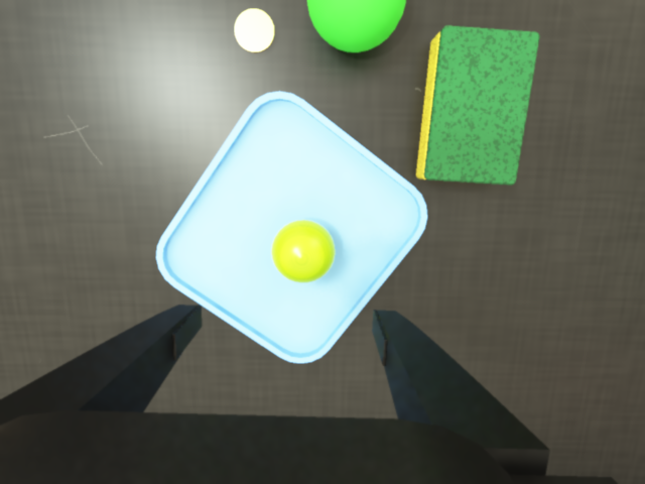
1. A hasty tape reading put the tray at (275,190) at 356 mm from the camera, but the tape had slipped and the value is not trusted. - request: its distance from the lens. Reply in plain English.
Maybe 256 mm.
